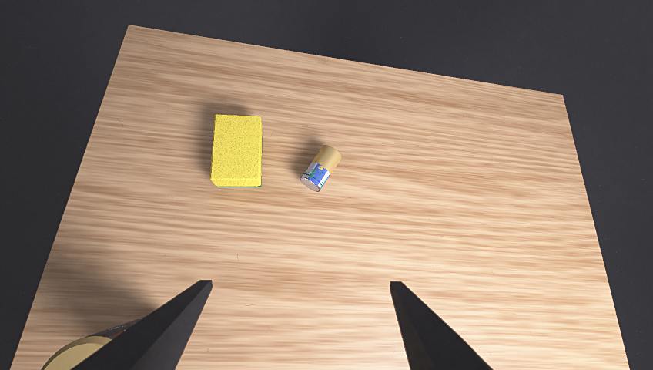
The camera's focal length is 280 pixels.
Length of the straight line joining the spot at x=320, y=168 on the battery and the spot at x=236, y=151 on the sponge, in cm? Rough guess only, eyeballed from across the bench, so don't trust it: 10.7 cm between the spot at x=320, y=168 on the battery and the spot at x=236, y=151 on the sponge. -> 11.4 cm
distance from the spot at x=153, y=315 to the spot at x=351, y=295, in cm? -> 30.7 cm
